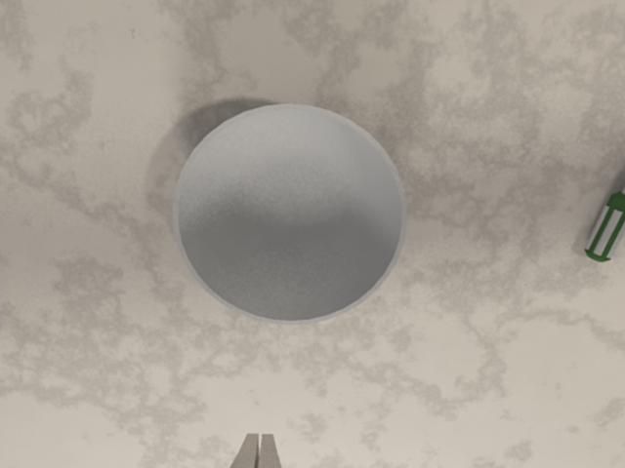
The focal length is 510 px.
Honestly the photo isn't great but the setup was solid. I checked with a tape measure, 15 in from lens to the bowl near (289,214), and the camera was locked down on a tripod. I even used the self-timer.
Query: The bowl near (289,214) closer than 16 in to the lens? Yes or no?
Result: Yes.
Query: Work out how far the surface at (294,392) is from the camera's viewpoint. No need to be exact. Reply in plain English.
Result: The camera is separated from the surface at (294,392) by 18 in.
